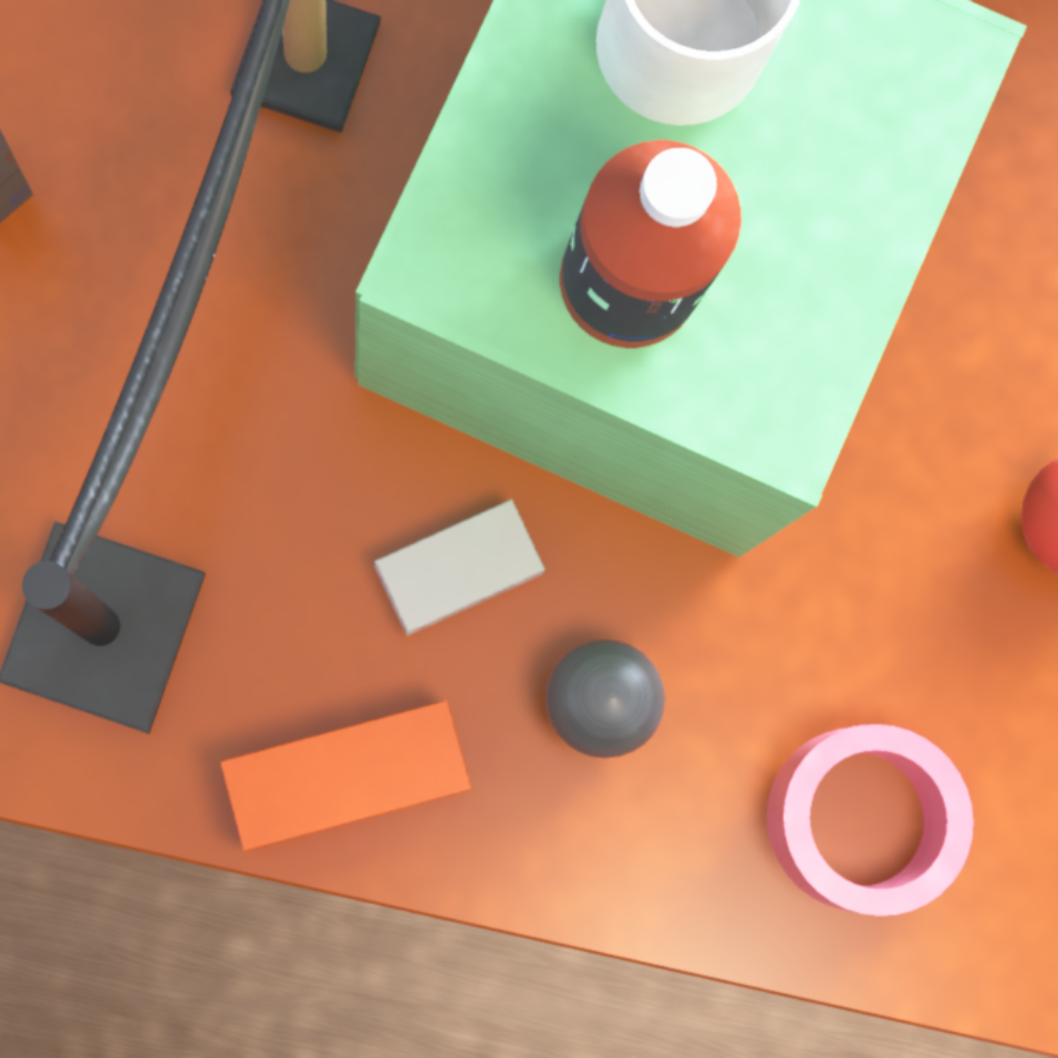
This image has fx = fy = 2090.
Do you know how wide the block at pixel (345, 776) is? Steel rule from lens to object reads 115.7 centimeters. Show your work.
Depth ≈ 115.7 cm (as stated)
Opposite edges: (333, 730), (357, 820)
Size in pixels = √((357 − 333)² + (820 − 730)²) = 93 px
Actual size = depth × size in pixels / focal length = 115.7 × 93 / 2090 = 5.1 cm
